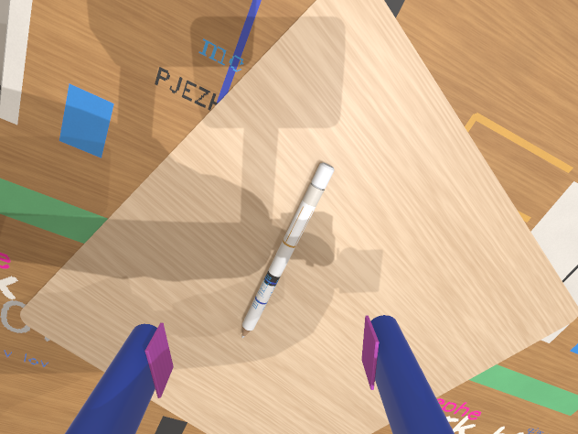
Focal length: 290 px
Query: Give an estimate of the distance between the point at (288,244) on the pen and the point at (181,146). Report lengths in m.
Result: 0.076 metres
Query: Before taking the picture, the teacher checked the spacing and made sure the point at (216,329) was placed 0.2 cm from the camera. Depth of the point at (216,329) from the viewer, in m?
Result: About 0.196 metres, going by the photo. Is 0.2 cm a typo?
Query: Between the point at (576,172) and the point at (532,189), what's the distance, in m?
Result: 0.024 metres
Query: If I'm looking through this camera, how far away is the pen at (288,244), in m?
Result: 0.164 metres
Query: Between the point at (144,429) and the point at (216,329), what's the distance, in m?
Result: 0.124 metres
